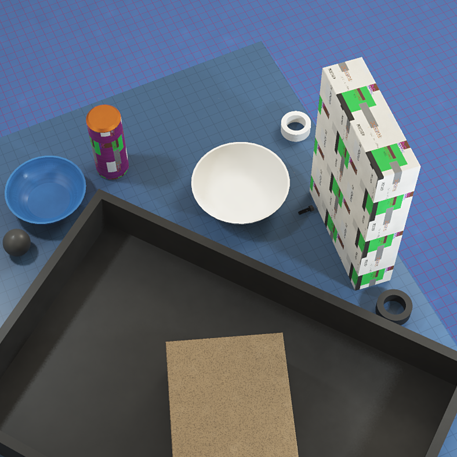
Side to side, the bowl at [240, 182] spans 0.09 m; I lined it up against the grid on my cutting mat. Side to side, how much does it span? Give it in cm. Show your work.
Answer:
Real size = 9.0 cm (from the question)
There's nothing to calculate: the width is 9.0 cm.
